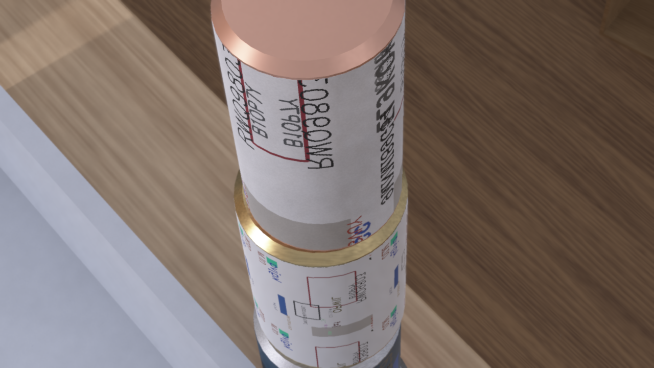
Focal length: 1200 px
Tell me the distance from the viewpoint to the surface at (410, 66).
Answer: 198.2 cm
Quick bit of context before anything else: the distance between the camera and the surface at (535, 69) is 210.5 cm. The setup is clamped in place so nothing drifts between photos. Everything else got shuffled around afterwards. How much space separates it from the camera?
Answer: 210.5 cm
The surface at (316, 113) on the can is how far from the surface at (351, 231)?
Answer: 8.9 cm
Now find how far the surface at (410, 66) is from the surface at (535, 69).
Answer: 21.8 cm
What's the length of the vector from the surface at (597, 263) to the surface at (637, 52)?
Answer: 43.5 cm
